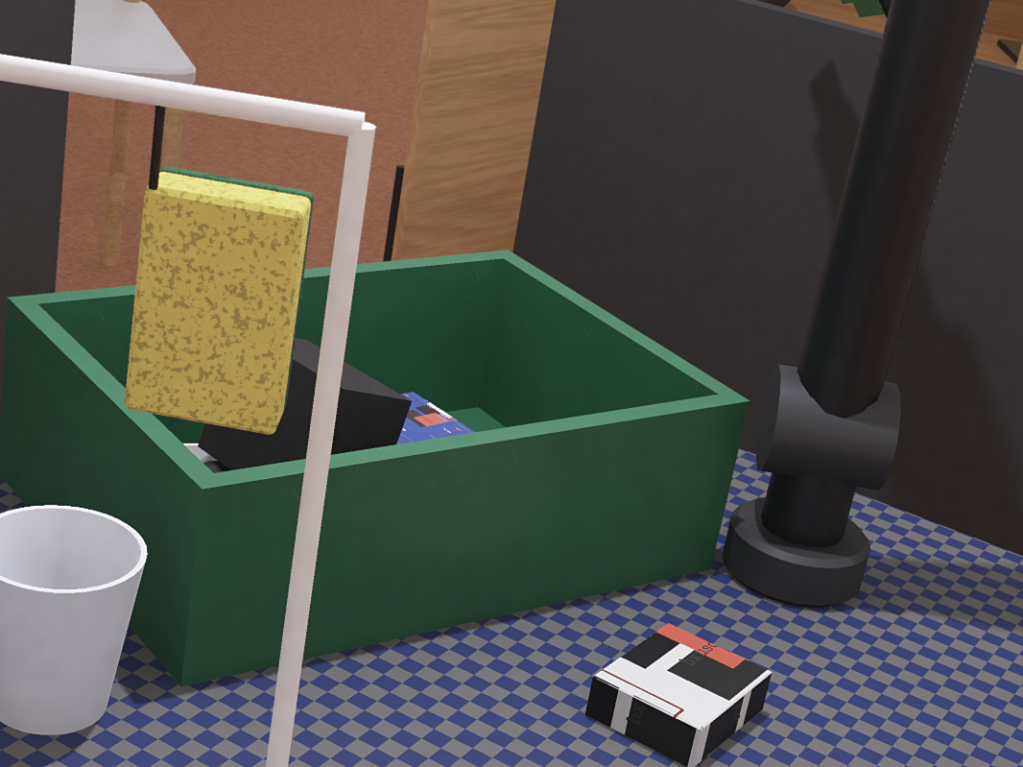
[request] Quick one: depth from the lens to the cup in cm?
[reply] 94 cm
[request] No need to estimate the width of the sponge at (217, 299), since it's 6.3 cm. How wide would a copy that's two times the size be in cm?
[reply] 12.6 cm
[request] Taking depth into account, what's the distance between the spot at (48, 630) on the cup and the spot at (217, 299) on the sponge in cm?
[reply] 33.7 cm
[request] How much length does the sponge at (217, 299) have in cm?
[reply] 9.8 cm
